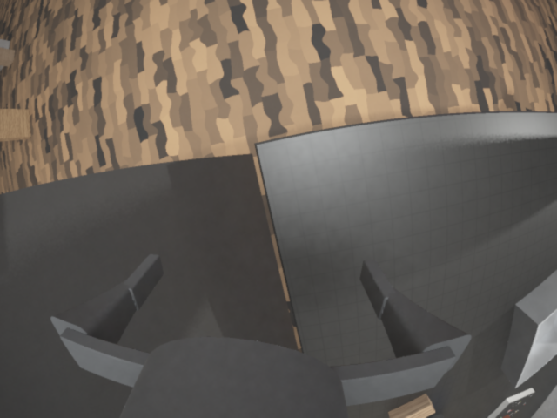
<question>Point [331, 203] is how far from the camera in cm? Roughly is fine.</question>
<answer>20</answer>
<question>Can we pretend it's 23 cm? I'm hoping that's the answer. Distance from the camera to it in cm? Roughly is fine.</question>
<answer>20</answer>
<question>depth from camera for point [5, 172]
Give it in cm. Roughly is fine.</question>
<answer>96</answer>
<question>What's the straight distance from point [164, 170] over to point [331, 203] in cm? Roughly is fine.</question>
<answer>19</answer>
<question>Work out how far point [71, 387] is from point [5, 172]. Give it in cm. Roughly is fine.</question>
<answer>206</answer>
